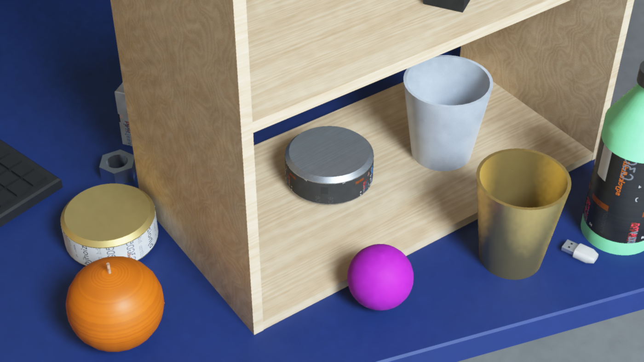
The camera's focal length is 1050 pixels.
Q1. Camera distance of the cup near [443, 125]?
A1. 98.1 cm.

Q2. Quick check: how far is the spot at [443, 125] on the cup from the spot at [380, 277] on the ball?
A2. 18.6 cm.

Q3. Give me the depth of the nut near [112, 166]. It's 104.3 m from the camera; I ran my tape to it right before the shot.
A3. Roughly 104.3 cm. The 104.3 m figure must have the wrong number or unit.

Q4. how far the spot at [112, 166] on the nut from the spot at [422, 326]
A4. 35.9 cm.

